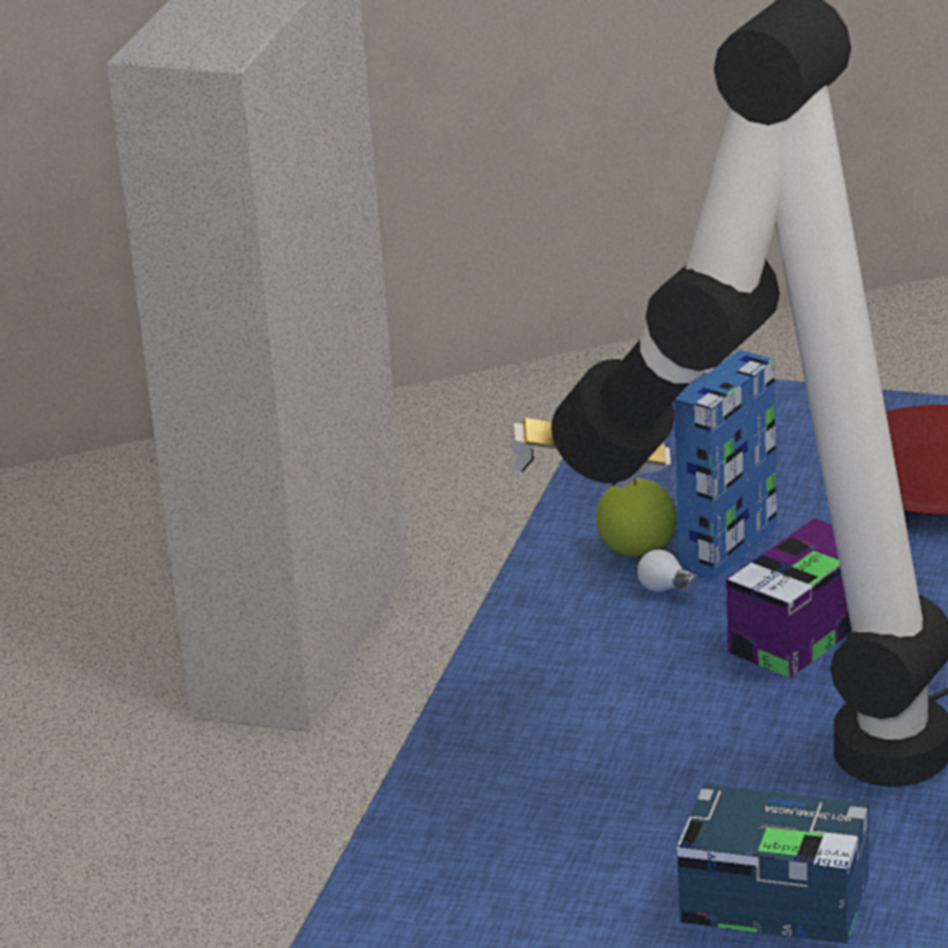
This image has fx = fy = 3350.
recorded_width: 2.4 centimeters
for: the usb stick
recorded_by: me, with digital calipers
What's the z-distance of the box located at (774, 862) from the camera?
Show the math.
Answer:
Real size ≈ 14.6 cm
Edges: (678, 852), (868, 874)
Apparent size = √((868 − 678)² + (874 − 852)²) = 191 px
Distance = focal length × real size ÷ apparent size = 3350 × 14.6 ÷ 191 = 256.1 cm
